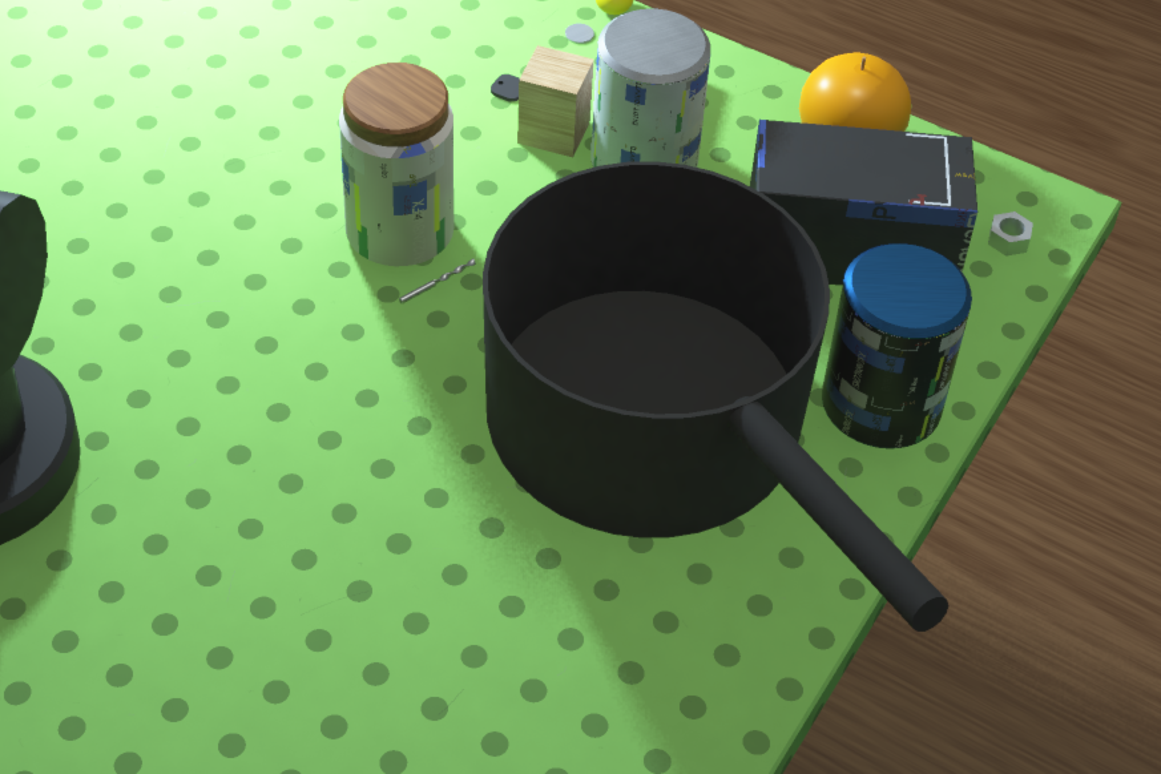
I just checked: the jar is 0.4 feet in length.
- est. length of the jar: 0.4 feet.
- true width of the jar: 0.2 feet.
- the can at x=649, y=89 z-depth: 3.9 feet.
